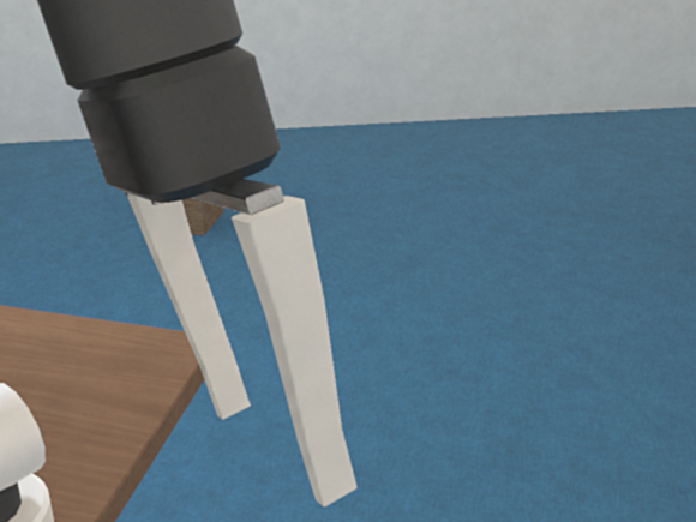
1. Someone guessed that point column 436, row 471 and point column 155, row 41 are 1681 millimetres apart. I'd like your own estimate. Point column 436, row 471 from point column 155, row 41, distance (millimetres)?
About 1635 millimetres, straight-line.
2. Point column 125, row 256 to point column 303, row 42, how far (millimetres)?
That's roughly 1402 millimetres.
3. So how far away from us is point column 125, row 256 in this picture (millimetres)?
I'd estimate 2650 millimetres.
